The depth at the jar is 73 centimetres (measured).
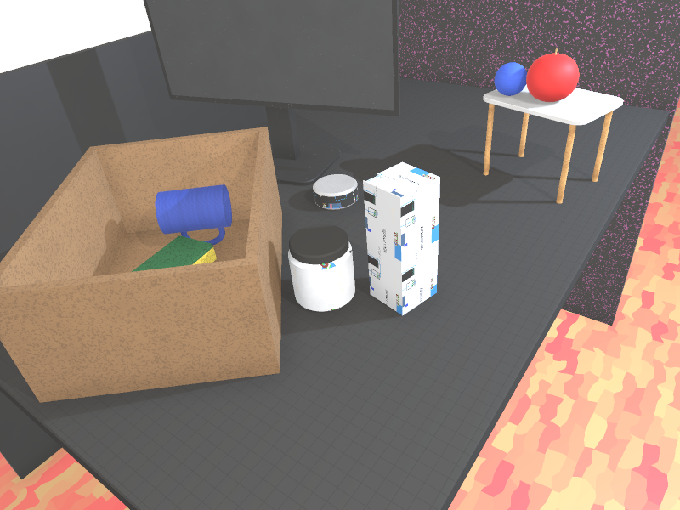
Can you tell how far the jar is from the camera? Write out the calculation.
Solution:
Distance: about 73.0 cm (given)
So the depth is 73.0 cm.
